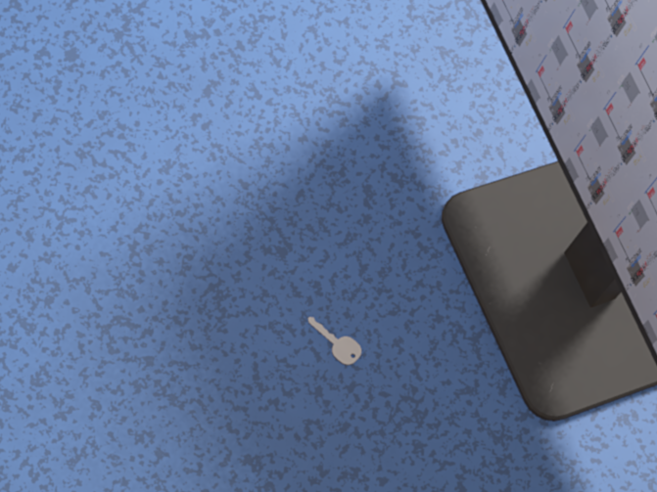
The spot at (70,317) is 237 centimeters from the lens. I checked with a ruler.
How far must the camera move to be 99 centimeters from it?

Going by the figure you gave, it's 138 centimeters.

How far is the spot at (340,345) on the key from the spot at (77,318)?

It comes to 29 centimeters.

